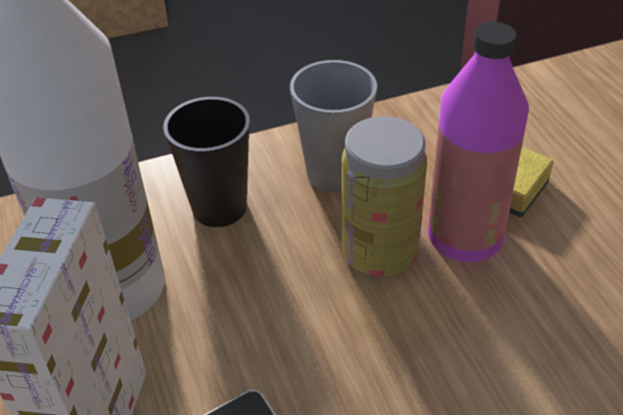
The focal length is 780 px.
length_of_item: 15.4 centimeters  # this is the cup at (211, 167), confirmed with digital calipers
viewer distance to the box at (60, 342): 59.3 centimeters
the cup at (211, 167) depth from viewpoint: 87.4 centimeters
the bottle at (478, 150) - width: 8.8 centimeters
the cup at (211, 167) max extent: 15.4 centimeters
